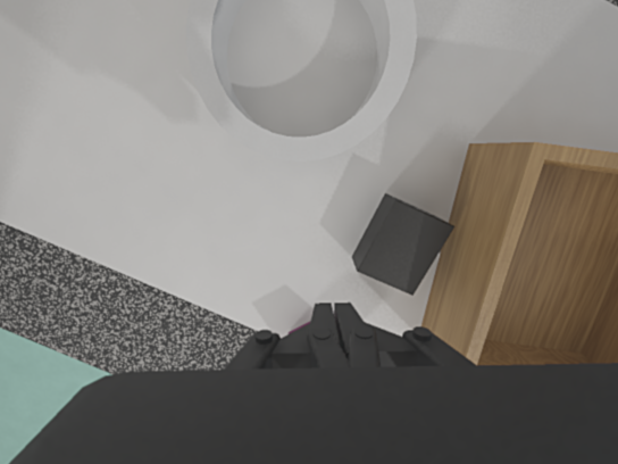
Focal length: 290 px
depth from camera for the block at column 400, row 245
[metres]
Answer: About 0.148 m from the camera.
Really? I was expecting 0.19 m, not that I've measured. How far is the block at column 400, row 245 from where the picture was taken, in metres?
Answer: Depth: 0.148 m.
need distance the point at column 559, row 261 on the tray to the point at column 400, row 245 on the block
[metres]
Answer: 0.098 m or so.
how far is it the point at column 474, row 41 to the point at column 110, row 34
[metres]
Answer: Straight line: 0.181 m.
